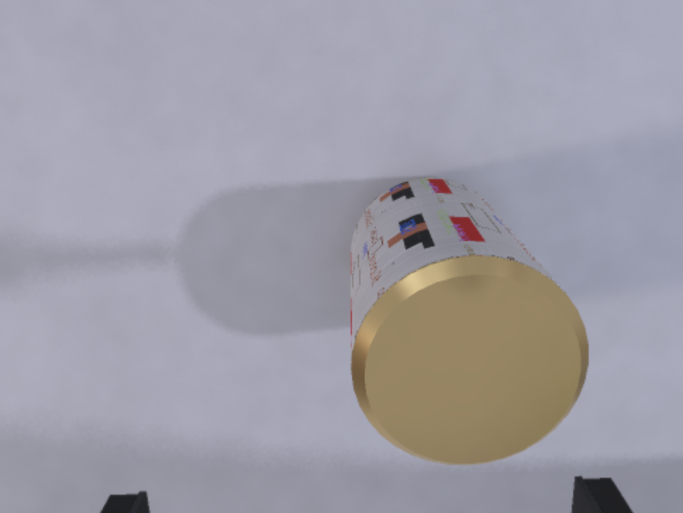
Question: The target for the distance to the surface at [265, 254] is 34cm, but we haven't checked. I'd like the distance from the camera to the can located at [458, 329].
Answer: Around 16.9cm.

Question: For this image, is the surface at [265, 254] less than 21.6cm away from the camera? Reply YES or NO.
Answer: NO.

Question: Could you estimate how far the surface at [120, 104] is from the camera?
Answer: It's 25.5cm away.

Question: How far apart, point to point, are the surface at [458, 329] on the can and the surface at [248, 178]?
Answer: It comes to 13.7cm.

